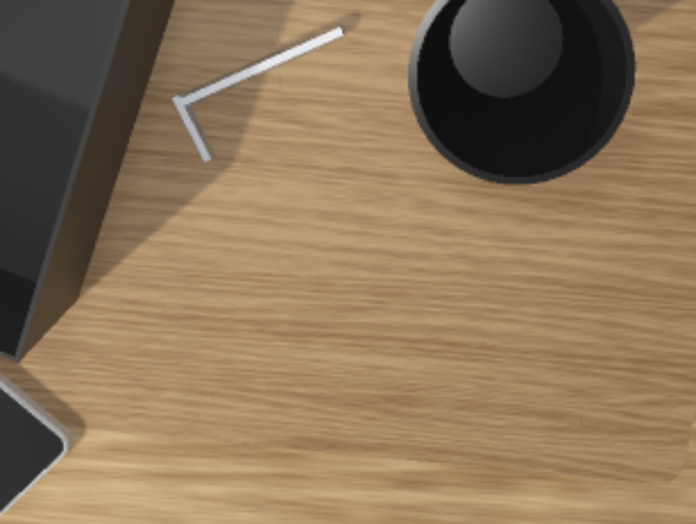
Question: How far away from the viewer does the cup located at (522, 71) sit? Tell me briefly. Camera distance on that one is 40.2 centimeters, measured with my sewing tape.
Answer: That's given as 40.2 centimeters.

